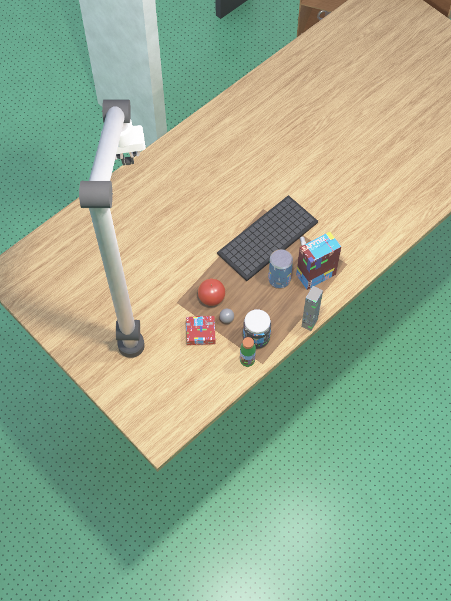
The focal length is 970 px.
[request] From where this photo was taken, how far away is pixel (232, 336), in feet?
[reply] 9.1 feet.
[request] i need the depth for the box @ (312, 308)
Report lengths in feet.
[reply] 8.7 feet.
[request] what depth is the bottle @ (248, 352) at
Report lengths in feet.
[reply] 8.7 feet.
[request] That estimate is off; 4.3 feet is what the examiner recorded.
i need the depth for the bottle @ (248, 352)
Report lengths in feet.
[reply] 4.3 feet.
